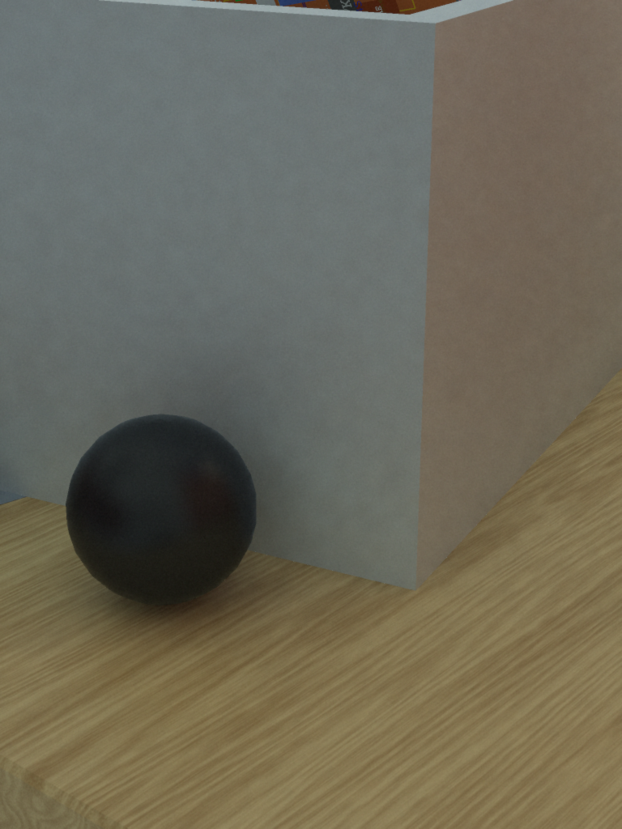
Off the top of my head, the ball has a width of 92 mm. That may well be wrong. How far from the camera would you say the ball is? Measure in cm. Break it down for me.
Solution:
Actual span ≈ 5.5 cm
Endpoints: (66, 509), (256, 509)
Span in the image = 256 - 66 = 190 px
Focal length ≈ 1490 px
Depth = focal length × actual span / span in the image = 1490 × 5.5 / 190 = 43.1 cm
